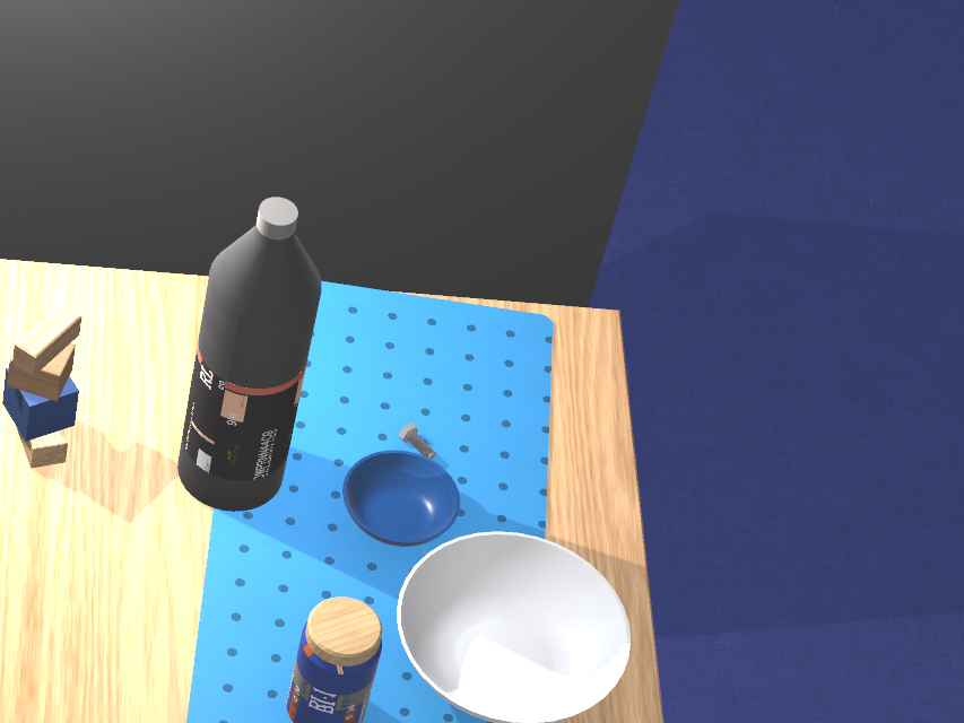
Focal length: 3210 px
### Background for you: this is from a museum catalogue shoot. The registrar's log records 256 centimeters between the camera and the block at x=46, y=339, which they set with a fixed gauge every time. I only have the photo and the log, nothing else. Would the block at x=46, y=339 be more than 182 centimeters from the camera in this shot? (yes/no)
yes

